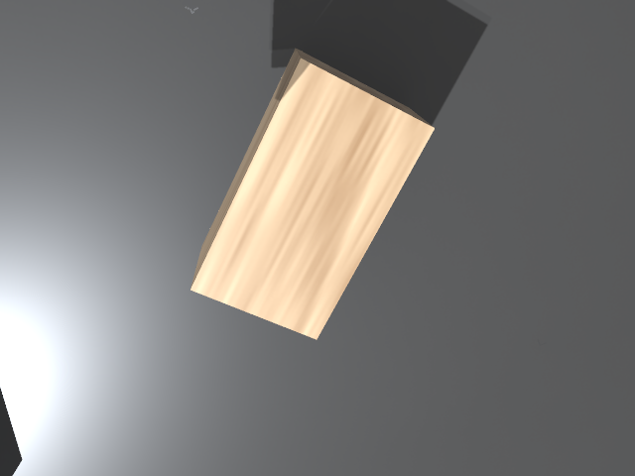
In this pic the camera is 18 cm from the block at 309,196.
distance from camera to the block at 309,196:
18 cm.
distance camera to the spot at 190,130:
20.6 cm.
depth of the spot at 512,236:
22.8 cm.
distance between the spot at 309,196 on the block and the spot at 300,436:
11.8 cm.
